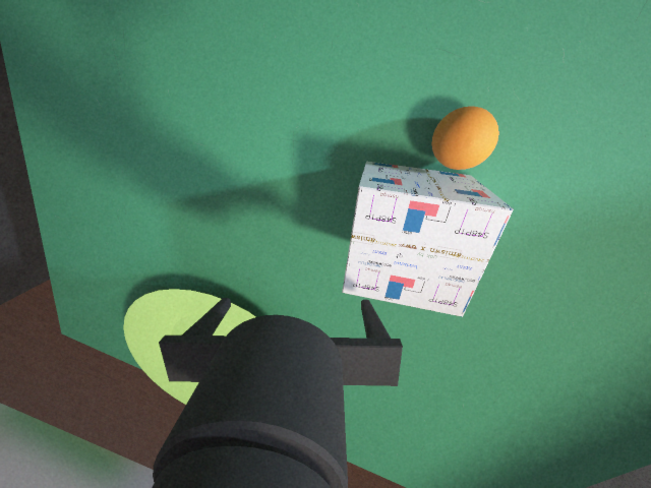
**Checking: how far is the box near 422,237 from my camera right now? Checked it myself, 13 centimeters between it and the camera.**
13 centimeters

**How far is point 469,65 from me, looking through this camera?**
14.8 centimeters

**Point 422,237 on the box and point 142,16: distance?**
22.3 centimeters

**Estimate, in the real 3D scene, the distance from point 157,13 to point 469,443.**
49.2 centimeters

